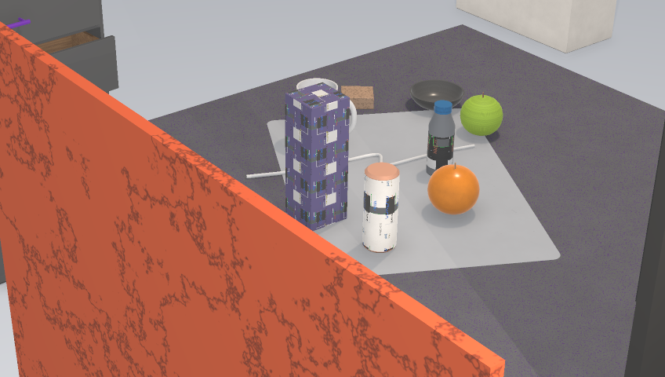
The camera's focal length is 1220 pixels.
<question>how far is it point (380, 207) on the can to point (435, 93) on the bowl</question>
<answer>around 0.59 meters</answer>
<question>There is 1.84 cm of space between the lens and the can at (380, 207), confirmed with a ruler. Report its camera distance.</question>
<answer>About 1.84 meters, going by the photo. Is 1.84 cm a typo?</answer>
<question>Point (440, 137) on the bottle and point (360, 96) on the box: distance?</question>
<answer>around 0.31 meters</answer>
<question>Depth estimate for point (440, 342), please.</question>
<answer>around 1.22 meters</answer>
